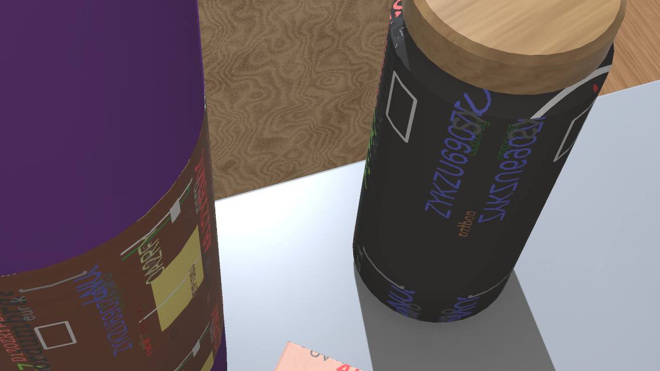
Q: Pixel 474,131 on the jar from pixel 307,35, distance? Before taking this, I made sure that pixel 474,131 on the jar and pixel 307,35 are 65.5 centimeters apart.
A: Using the given value, 65.5 centimeters.
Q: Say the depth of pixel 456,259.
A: That's 31 centimeters.
